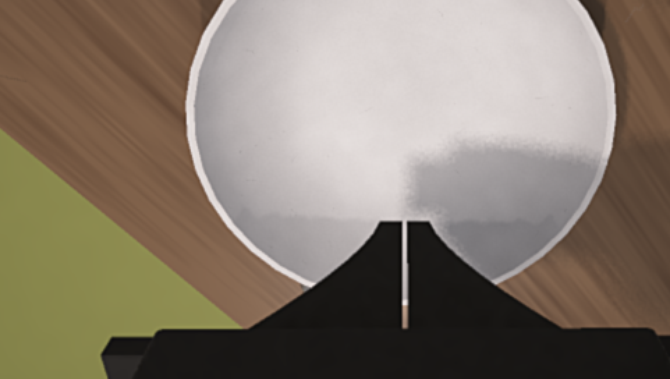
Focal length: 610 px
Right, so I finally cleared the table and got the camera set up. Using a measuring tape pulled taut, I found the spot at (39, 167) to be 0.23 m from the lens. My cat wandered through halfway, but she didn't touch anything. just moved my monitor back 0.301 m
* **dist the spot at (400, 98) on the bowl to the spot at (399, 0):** 0.032 m.
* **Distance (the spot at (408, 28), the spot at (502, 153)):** 0.053 m.
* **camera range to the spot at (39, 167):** 0.23 m.
